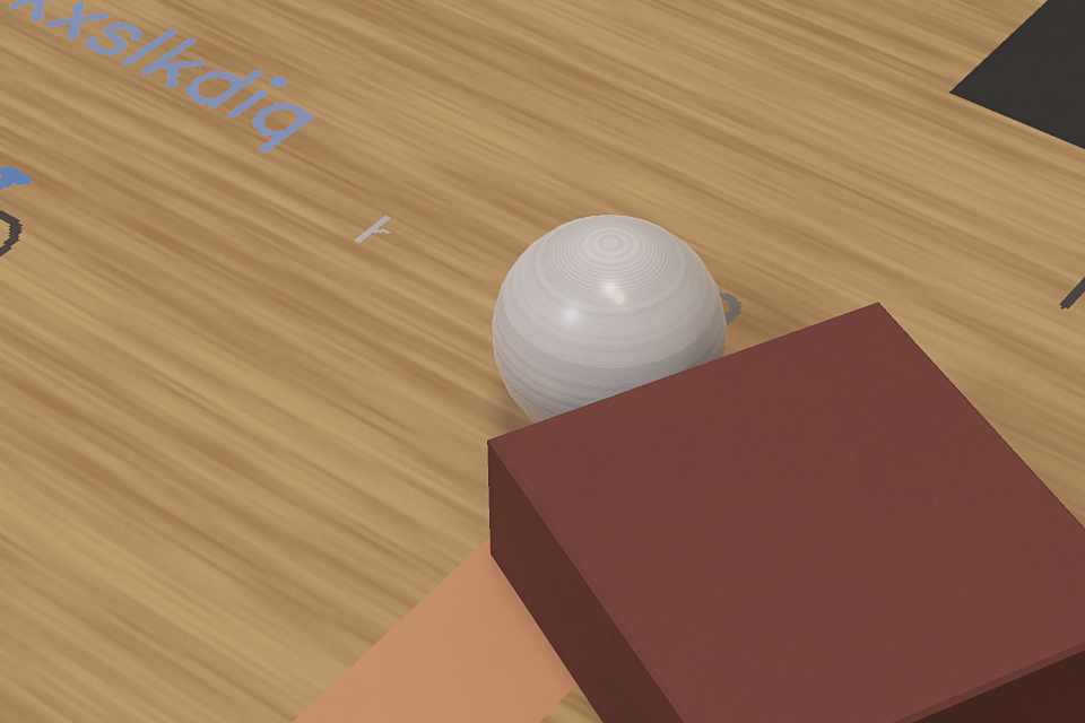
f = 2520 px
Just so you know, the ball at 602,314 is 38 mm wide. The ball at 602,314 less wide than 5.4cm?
yep

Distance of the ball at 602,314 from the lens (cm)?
41.1cm

